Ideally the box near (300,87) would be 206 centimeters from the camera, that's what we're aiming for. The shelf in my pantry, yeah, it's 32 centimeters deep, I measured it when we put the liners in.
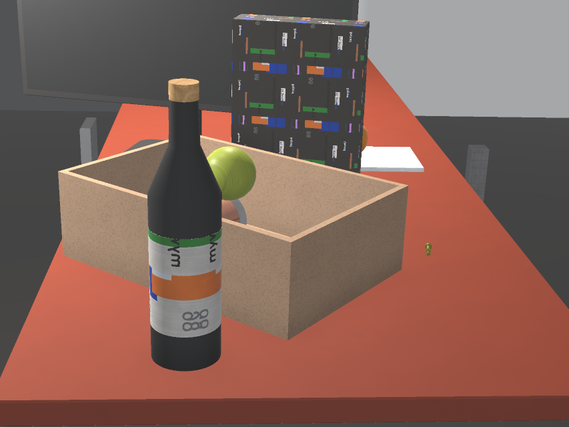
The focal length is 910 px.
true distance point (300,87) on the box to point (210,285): 46 centimeters
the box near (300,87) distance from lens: 131 centimeters
